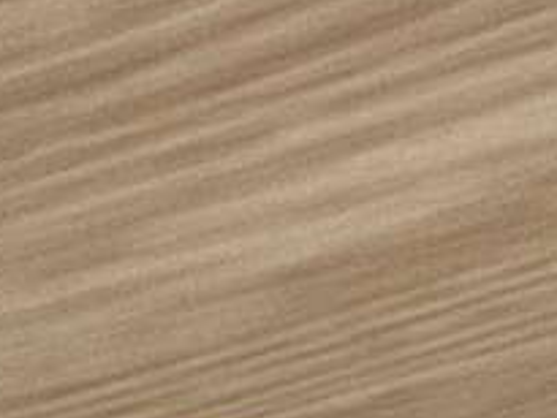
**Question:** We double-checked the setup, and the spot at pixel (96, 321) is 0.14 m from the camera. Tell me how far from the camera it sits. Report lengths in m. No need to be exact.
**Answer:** 0.14 m.

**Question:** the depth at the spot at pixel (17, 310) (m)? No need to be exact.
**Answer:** Roughly 0.14 m.

